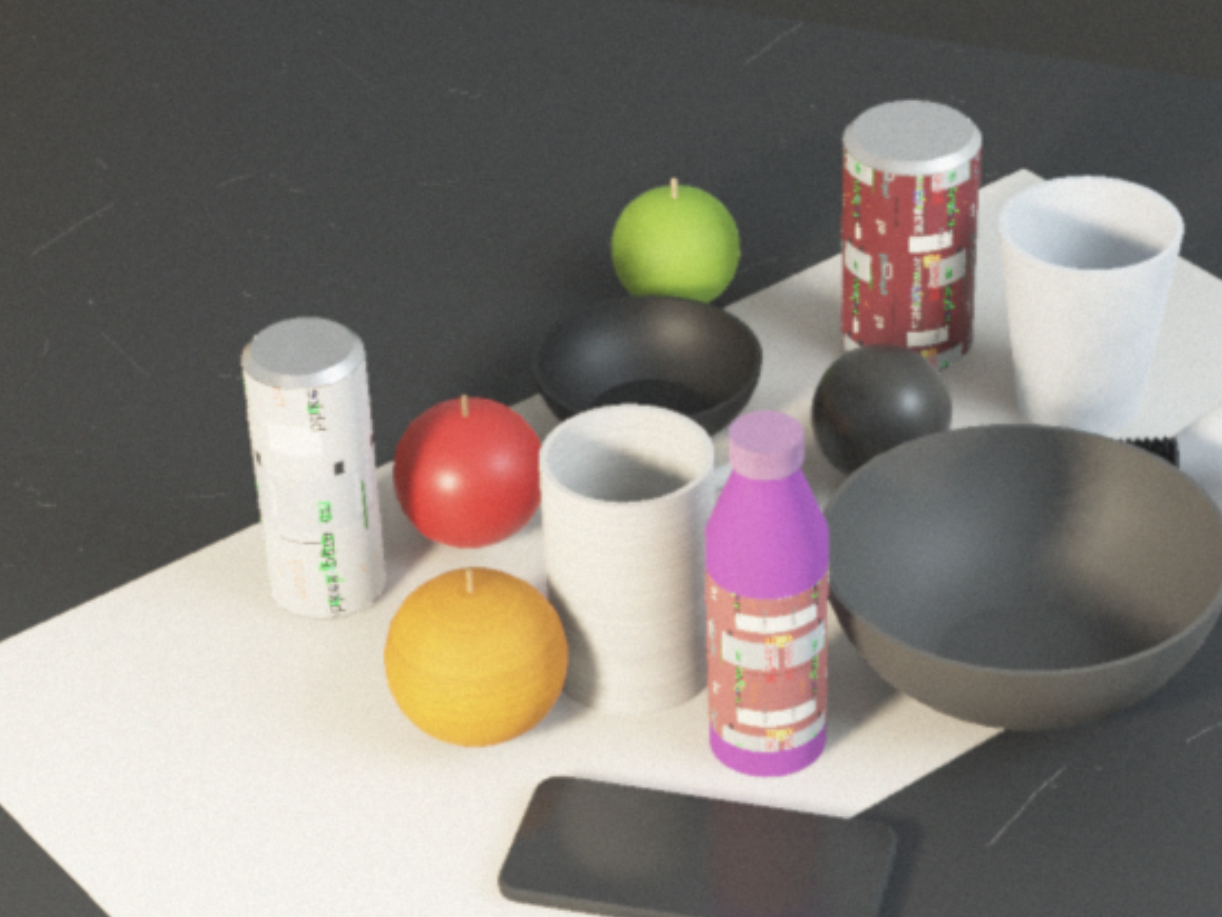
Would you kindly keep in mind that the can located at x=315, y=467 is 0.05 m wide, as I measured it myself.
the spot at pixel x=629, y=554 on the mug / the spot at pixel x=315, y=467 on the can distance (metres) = 0.15
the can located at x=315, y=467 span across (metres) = 0.05
